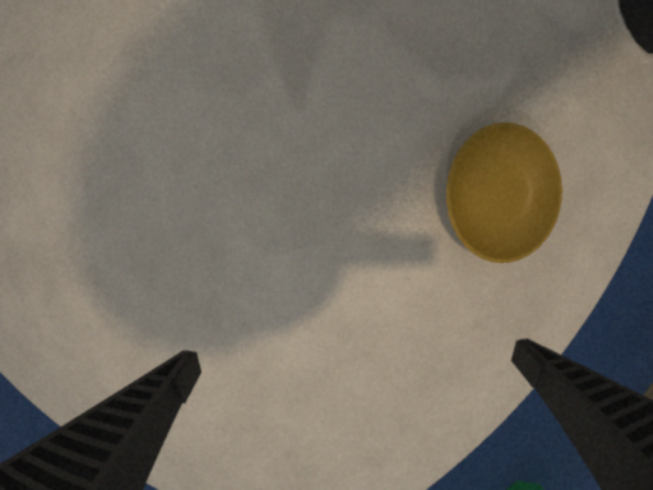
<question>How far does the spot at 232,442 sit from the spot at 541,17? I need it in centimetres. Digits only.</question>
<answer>50.7</answer>
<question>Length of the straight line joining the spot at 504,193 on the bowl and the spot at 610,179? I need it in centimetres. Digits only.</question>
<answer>13.5</answer>
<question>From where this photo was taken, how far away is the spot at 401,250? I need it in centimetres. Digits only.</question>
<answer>24.3</answer>
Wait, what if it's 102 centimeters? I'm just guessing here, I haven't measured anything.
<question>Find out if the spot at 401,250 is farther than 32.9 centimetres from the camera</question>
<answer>No</answer>
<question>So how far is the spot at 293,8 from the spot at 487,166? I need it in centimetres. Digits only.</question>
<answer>18.8</answer>
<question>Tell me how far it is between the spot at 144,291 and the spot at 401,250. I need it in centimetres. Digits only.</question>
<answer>21.6</answer>
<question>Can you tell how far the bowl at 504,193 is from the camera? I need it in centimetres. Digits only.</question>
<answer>22.8</answer>
